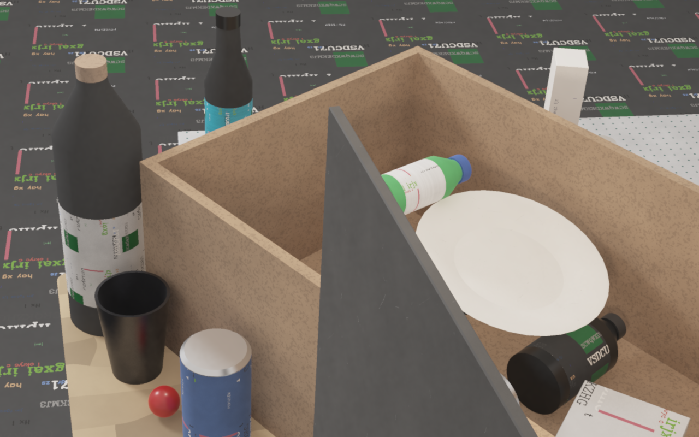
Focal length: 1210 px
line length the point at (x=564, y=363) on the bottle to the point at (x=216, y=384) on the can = 0.35m.
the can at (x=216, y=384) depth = 1.1m.
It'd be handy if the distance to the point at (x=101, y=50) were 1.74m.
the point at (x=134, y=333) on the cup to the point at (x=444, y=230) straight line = 0.33m.
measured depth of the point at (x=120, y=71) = 3.34m.
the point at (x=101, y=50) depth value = 3.43m.
